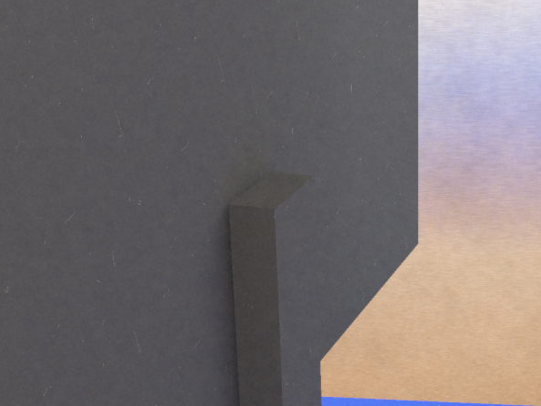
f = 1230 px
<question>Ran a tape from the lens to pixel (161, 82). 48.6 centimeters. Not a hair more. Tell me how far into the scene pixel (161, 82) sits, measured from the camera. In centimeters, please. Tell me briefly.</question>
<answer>48.6 centimeters from the camera.</answer>
